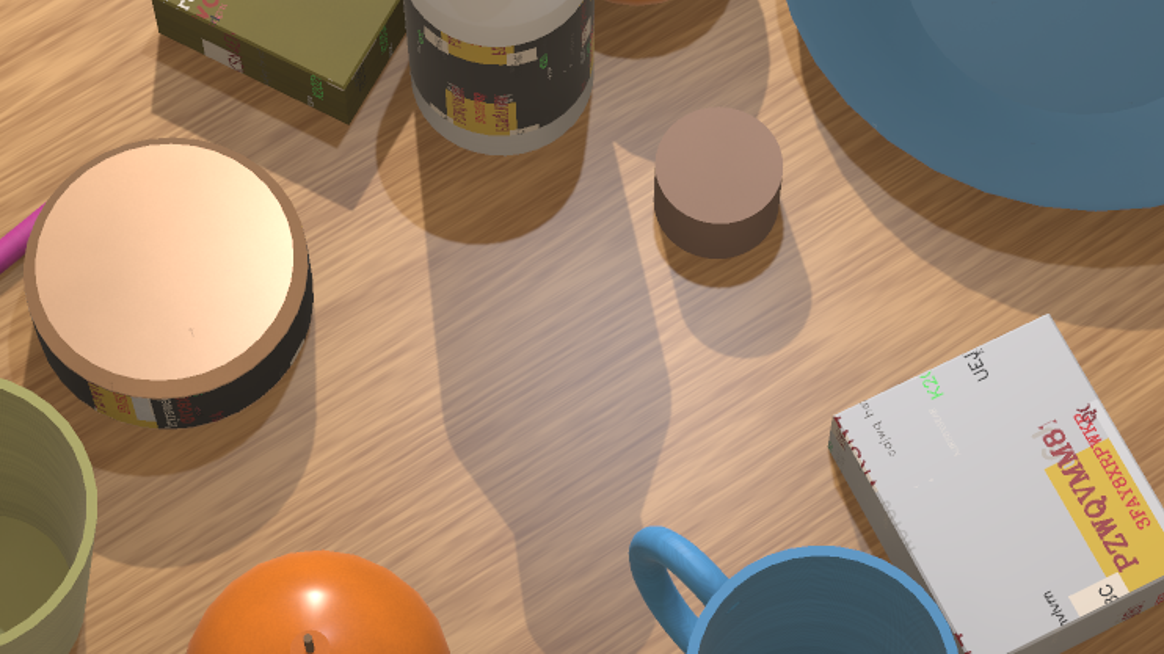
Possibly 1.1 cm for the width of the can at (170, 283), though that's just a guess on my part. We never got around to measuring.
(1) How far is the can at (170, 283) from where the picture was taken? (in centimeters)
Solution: 117.4
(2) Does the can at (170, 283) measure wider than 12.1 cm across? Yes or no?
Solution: No
